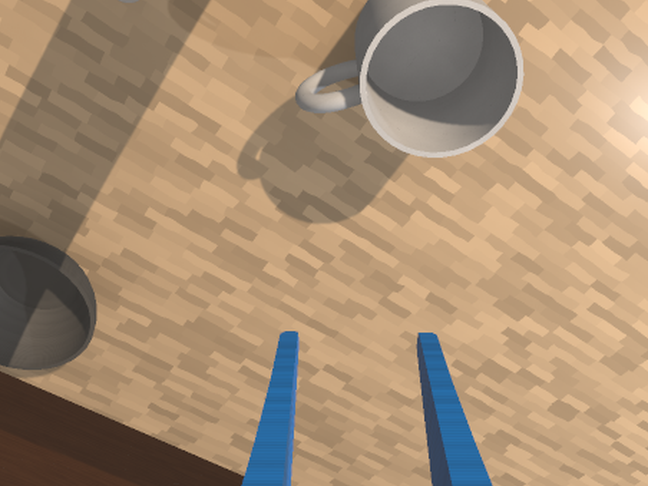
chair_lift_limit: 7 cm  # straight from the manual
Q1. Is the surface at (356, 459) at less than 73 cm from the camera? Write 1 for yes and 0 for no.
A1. 1

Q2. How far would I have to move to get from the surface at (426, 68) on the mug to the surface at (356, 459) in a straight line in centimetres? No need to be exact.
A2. From the surface at (426, 68) on the mug to the surface at (356, 459) it is 37 cm.

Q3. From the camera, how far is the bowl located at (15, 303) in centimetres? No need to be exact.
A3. The range from the camera to the bowl located at (15, 303) is 47 cm.

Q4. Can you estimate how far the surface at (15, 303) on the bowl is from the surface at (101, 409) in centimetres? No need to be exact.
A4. The 3D distance between the surface at (15, 303) on the bowl and the surface at (101, 409) comes to 13 cm.

